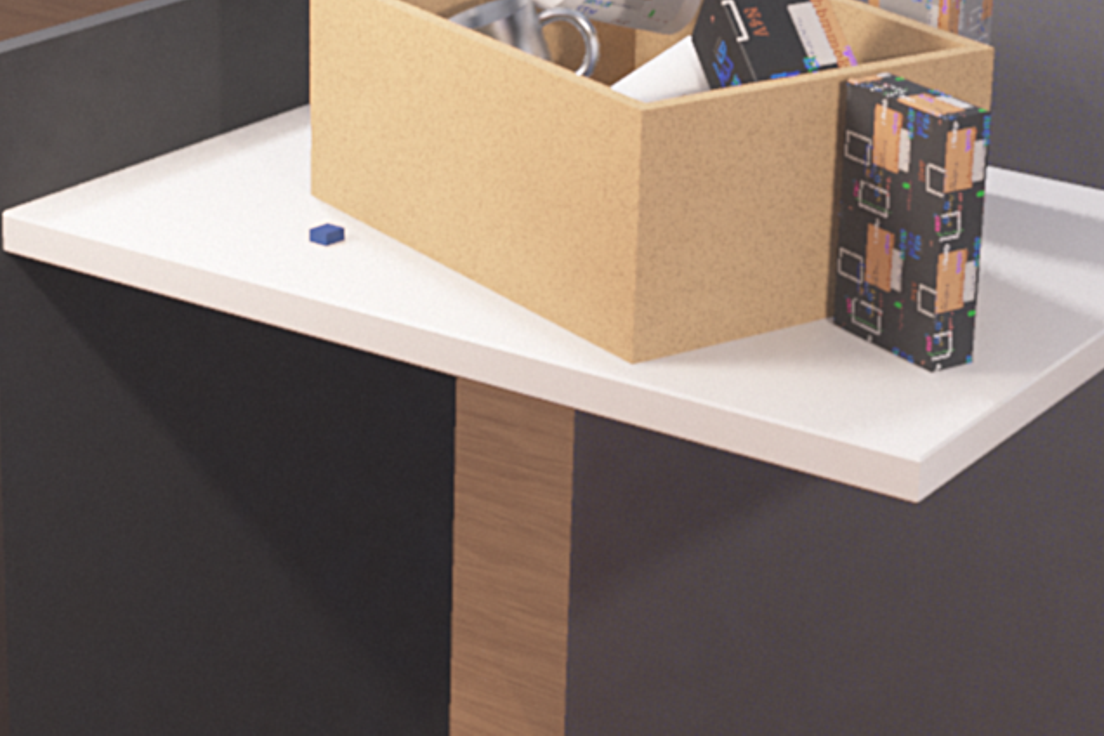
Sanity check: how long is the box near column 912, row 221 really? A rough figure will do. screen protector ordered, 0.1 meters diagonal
0.2 meters
